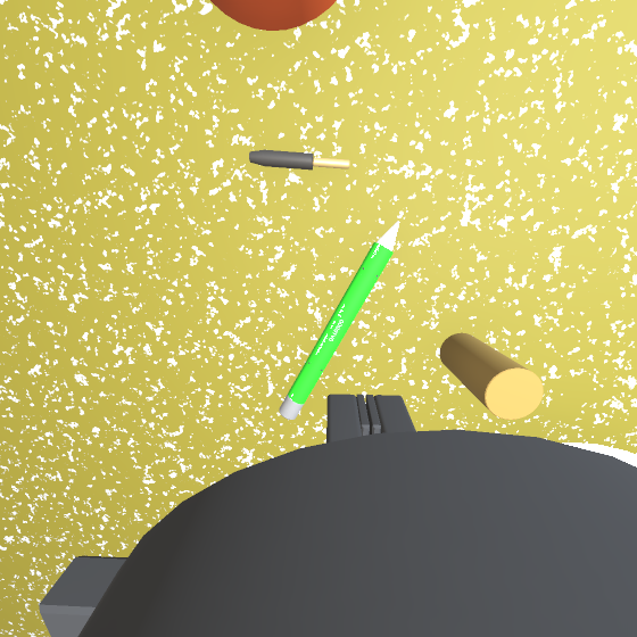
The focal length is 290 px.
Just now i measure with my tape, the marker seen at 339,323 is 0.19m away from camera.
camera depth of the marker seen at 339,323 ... 0.19m
